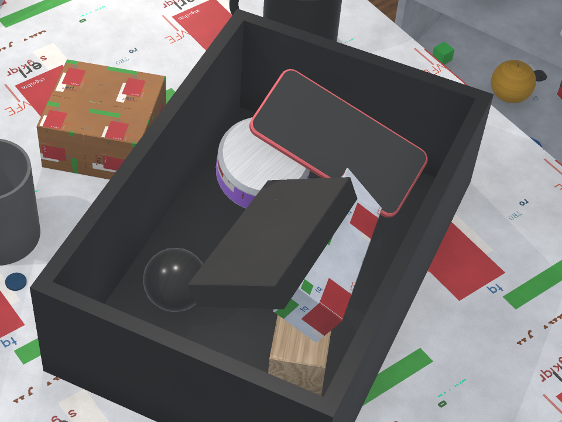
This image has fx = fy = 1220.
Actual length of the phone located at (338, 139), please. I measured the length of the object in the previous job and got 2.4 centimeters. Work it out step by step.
Distance ~ 108.6 cm
Edges: (266, 97), (411, 188)
Size in the image = sqrt((411 - 266)**2 + (188 - 97)**2) = 171 px
Actual size = distance * size in the image / focal length = 108.6 * 171 / 1220 = 15.2 cm
